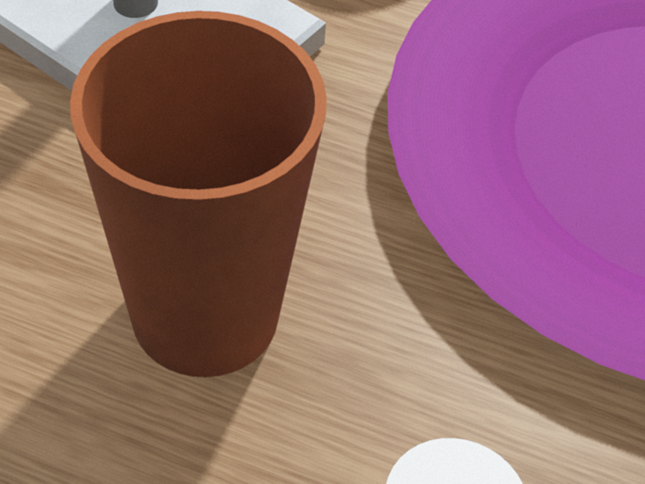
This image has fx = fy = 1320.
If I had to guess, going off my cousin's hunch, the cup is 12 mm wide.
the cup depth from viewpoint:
394 mm
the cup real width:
61 mm
